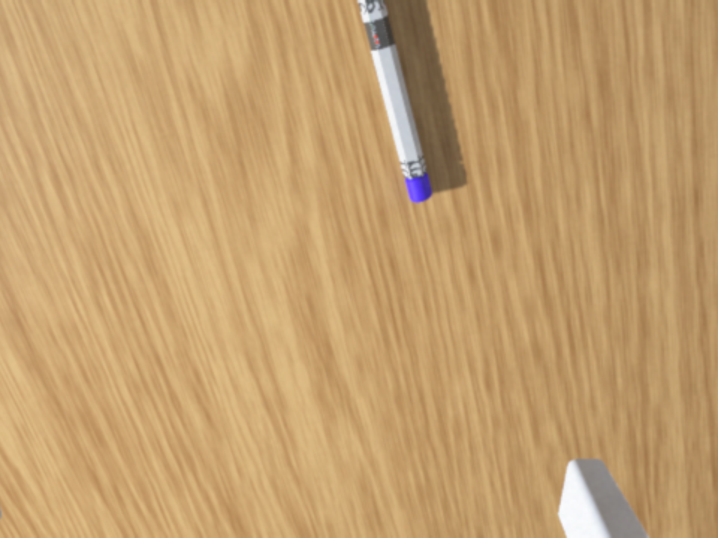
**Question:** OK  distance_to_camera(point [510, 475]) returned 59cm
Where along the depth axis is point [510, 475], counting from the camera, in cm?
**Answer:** 59cm.

